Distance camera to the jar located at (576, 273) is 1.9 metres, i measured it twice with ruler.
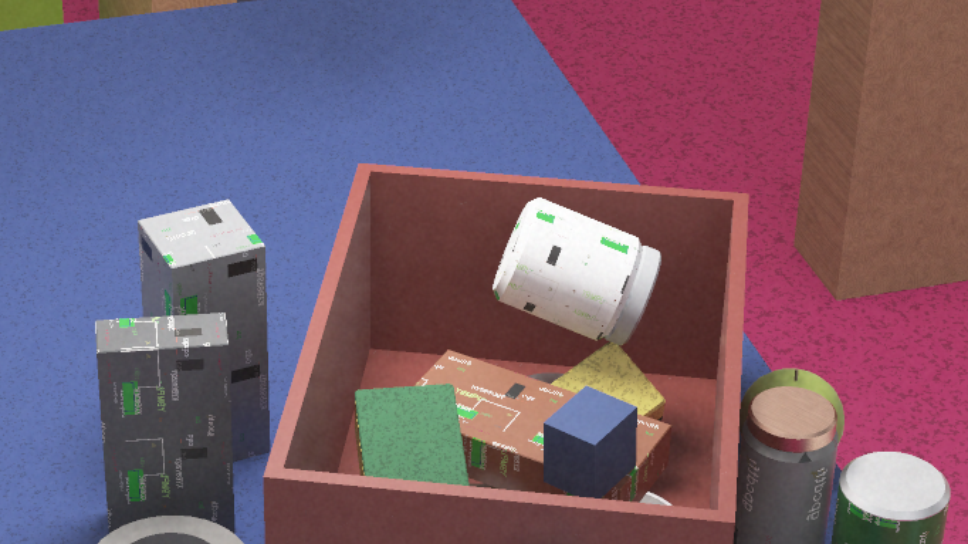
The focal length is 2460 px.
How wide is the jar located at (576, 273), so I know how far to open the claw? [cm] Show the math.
Distance = 190.0 cm (from the question)
Edge pixels: (507, 244), (648, 301)
Span in pixels = √((648 - 507)² + (301 - 244)²) = 152 px
Physical span = distance · span in pixels / focal length = 190.0 · 152 / 2460 = 11.7 cm
